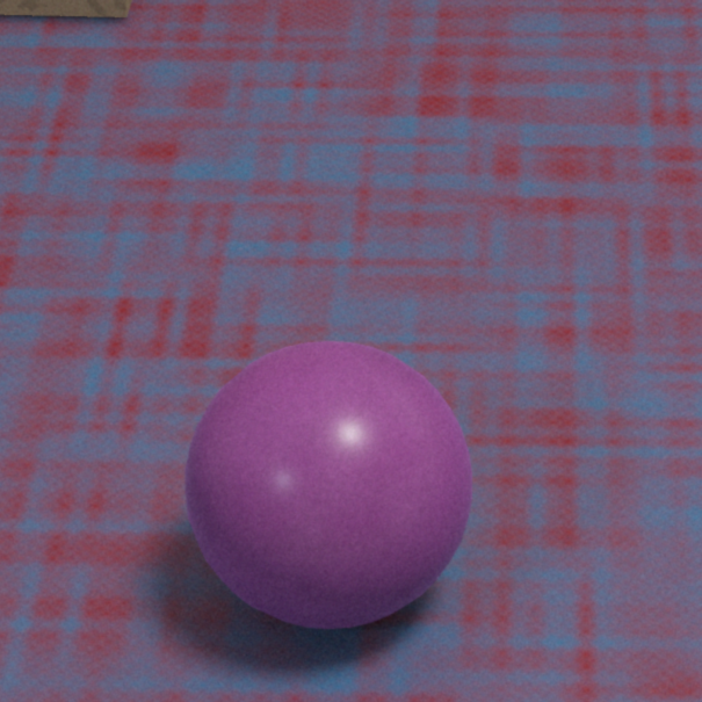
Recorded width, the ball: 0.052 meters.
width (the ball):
0.052 meters
